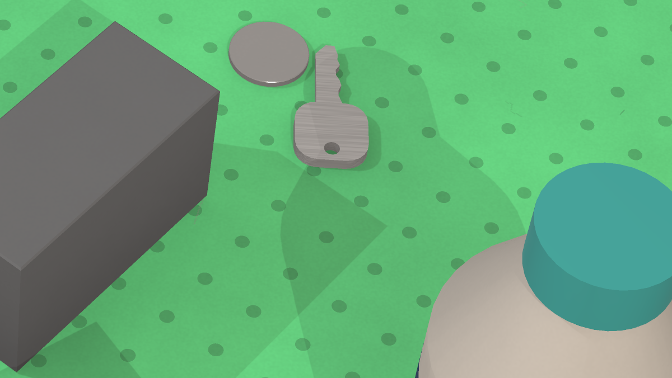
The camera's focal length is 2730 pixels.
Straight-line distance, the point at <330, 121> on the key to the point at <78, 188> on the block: 9.1 cm.
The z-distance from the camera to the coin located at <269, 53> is 70.3 cm.
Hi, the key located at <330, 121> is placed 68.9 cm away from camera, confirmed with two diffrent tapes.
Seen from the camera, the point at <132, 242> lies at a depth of 65 cm.
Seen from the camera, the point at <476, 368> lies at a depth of 52.6 cm.
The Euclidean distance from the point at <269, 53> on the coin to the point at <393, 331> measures 8.9 cm.
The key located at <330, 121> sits 68.9 cm from the camera.
